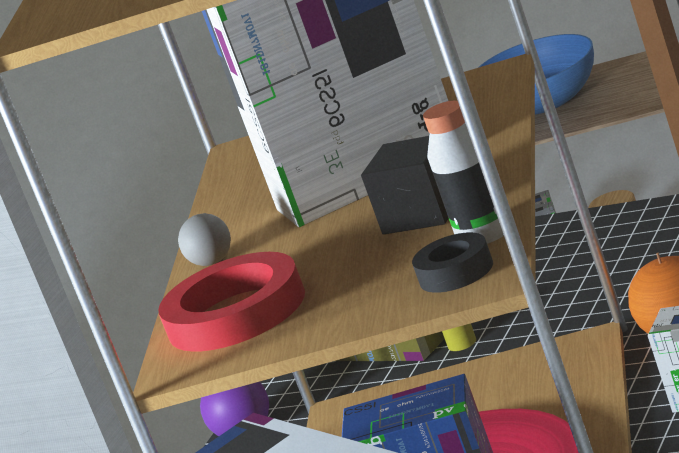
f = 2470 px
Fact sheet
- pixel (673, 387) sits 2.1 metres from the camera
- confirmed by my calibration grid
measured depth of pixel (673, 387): 2.1 metres
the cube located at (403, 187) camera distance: 1.89 metres
